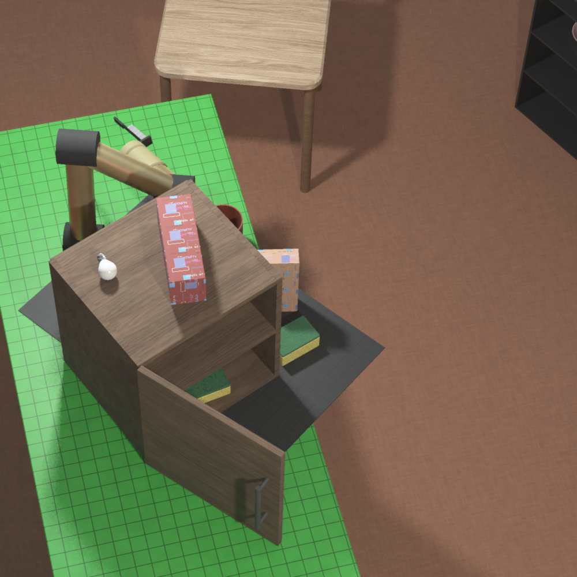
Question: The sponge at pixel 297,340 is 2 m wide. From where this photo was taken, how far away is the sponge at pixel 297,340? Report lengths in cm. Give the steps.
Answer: 2 m can't be right, so I'll go by the picture.
Actual span: about 8.6 cm
Edge pixels: (280, 347), (314, 328)
Span in the image = sqrt((314 - 280)^2 + (347 - 328)^2) = 39 px
Focal length: about 1730 px
Depth = focal length * actual span / span in the image = 1730 * 8.6 / 39 = 381.5 cm
